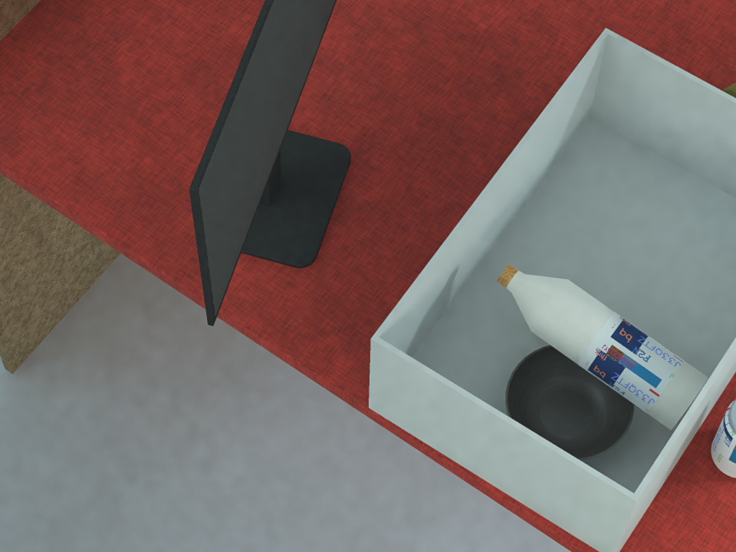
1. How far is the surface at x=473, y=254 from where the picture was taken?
About 2.68 m.
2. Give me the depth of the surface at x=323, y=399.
About 3.65 m.
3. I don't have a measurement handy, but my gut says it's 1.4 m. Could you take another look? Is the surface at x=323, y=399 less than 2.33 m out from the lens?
No.
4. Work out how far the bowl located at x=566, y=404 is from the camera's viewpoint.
About 2.65 m.
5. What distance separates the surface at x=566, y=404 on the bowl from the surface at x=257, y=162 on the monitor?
About 0.55 m.
